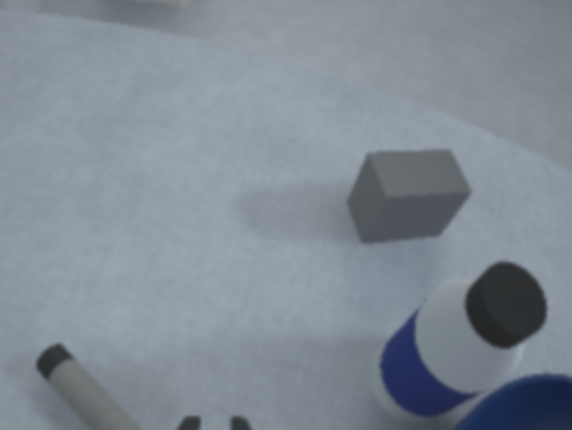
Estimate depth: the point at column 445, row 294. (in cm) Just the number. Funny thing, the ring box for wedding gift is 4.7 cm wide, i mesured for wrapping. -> 19
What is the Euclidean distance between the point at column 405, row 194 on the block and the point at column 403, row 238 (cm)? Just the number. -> 4.7
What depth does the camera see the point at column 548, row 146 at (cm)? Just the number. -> 138.7
